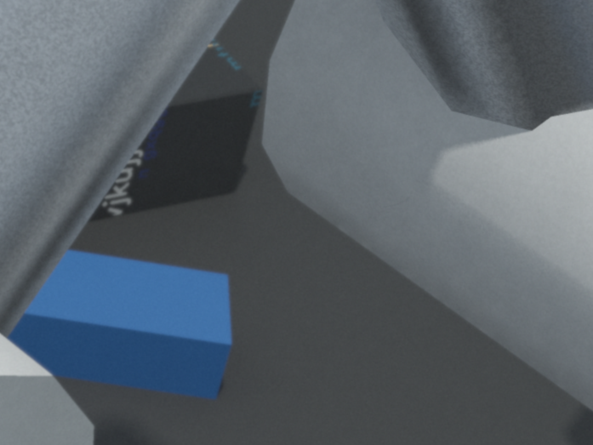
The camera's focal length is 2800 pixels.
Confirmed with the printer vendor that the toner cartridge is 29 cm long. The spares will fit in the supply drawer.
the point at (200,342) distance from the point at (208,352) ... 0.4 cm.
